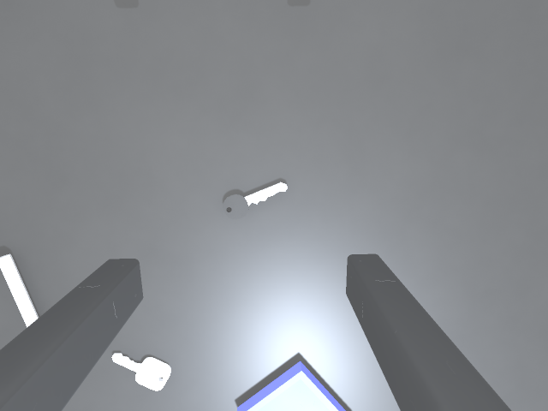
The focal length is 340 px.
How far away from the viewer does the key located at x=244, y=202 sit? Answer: 25.3 centimeters
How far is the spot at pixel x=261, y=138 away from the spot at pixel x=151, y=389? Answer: 22.7 centimeters
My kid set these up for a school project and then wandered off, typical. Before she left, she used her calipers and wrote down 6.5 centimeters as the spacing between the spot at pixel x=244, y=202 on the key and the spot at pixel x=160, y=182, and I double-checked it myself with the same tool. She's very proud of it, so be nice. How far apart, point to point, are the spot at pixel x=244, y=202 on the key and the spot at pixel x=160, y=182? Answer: 6.5 centimeters
